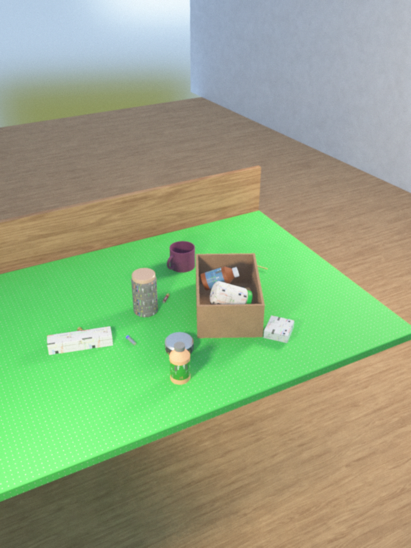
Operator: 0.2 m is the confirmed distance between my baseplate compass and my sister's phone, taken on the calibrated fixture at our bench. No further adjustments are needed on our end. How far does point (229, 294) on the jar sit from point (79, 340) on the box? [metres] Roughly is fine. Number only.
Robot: 0.5
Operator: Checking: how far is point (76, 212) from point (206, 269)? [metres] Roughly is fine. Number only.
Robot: 0.5
